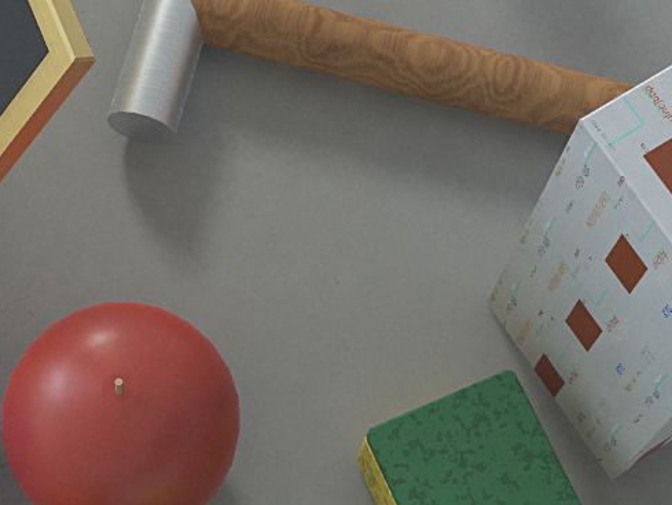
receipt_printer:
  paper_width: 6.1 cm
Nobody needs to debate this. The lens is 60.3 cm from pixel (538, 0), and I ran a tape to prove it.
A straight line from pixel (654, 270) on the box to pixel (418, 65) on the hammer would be 14.8 cm long.
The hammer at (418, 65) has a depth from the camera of 57 cm.
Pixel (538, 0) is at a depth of 60.3 cm.
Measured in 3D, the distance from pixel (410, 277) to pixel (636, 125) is 14.2 cm.
